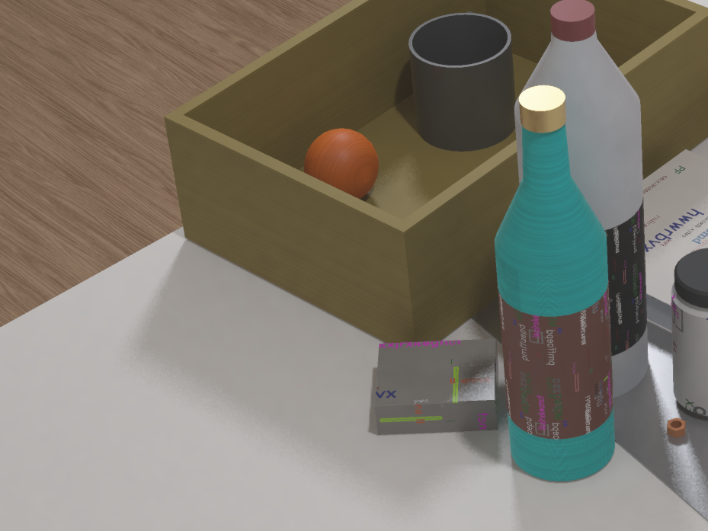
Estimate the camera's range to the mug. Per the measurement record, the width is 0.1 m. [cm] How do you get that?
Actual size ≈ 10.0 cm (your figure)
Edges: (413, 86), (514, 77)
Size in pixels = √((514 − 413)² + (86 − 77)²) = 101 px
Focal length ≈ 2350 px
Distance = focal length × actual size ÷ size in pixels = 2350 × 10.0 ÷ 101 = 232.7 cm
